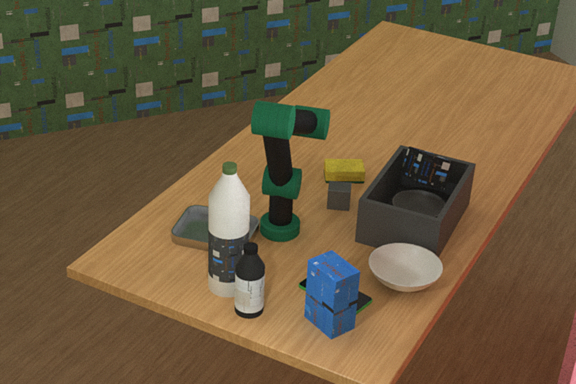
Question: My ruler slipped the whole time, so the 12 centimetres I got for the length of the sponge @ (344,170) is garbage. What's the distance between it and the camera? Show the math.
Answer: Actual size ≈ 10.9 cm
Endpoints: (323, 171), (365, 171)
Apparent size = 365 - 323 = 42 px
Focal length ≈ 980 px
Distance from the camera = focal length × actual size / apparent size = 980 × 10.9 / 42 = 254.3 cm
